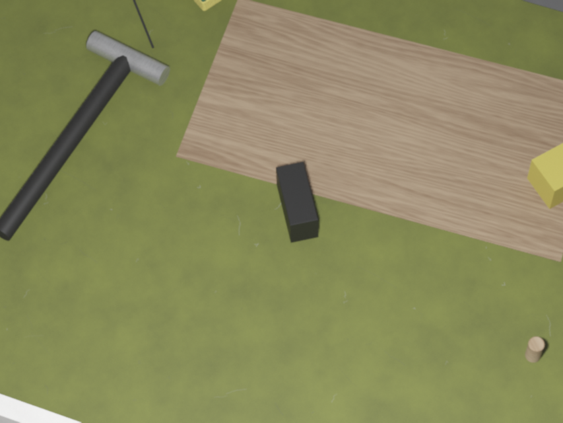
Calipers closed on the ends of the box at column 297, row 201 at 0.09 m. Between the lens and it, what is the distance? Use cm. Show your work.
Real span ≈ 9.0 cm (given)
Edges: (288, 164), (306, 239)
Apparent span = √((306 - 288)² + (239 - 164)²) = 77 px
Focal length ≈ 1610 px
Distance = focal length × real span / apparent span = 1610 × 9.0 / 77 = 188.2 cm
